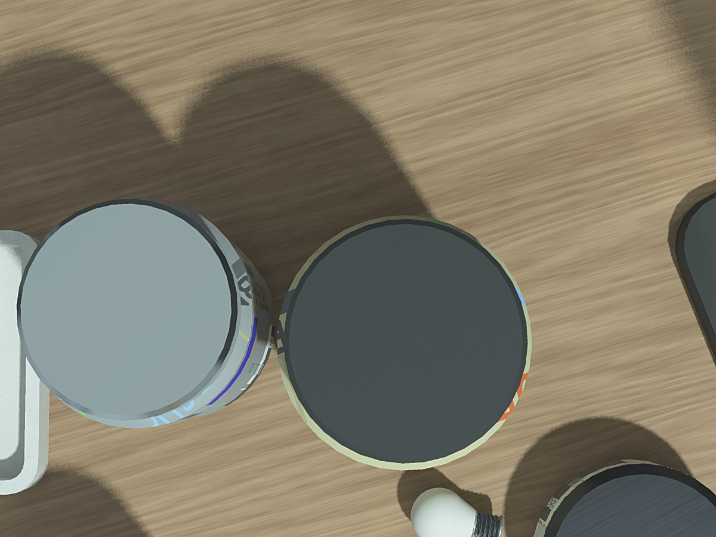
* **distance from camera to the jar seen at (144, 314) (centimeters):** 43.1
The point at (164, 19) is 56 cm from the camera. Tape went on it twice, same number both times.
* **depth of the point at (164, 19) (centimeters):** 56
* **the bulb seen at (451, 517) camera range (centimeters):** 51.7
